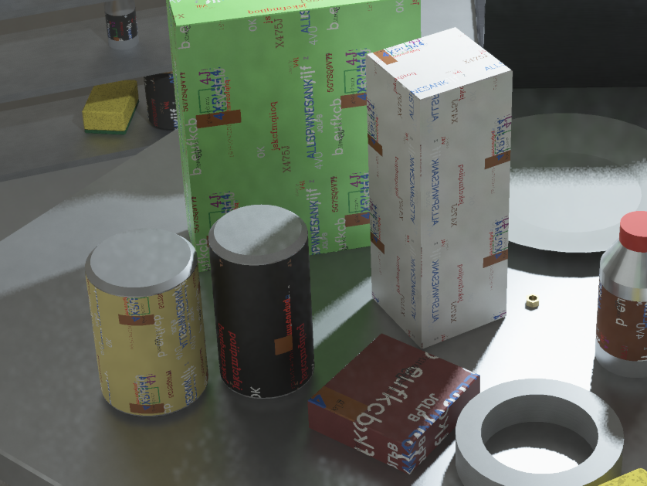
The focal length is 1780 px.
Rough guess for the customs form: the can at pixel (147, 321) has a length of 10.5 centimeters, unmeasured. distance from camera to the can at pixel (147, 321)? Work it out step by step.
True span: about 12.7 cm
Endpoints: (137, 228), (158, 416)
Apparent span = sqrt((158 - 137)^2 + (416 - 228)^2) = 189 px
Depth = focal length * true span / apparent span = 1780 * 12.7 / 189 = 119.6 cm
